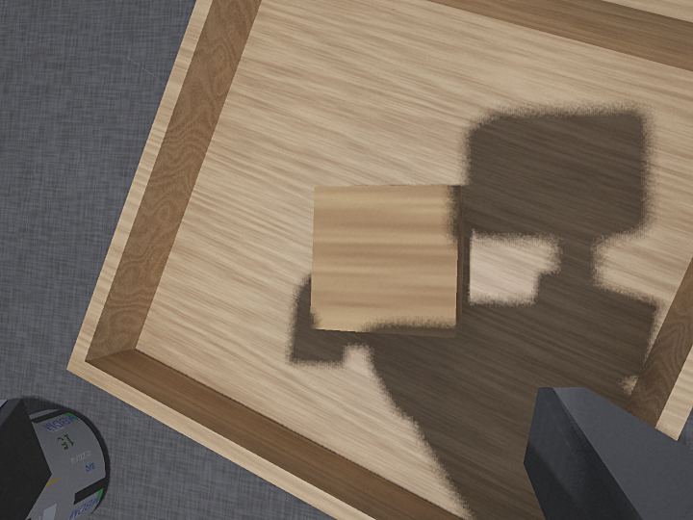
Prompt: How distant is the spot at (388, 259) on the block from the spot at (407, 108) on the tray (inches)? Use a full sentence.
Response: Between the spot at (407, 108) on the tray and the spot at (388, 259) on the block, the distance is 3.6 inches.

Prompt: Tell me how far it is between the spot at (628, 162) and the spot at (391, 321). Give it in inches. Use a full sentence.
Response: The segment joining the spot at (628, 162) and the spot at (391, 321) has a length of 5 inches.

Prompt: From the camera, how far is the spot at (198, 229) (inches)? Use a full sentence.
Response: The spot at (198, 229) has a depth from the camera of 11 inches.

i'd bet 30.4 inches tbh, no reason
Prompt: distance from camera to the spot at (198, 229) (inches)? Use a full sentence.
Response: Relative to the camera, the spot at (198, 229) sits at a depth of 11 inches.

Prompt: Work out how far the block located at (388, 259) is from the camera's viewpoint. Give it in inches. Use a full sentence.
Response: The camera sees the block located at (388, 259) at a depth of 7.7 inches.

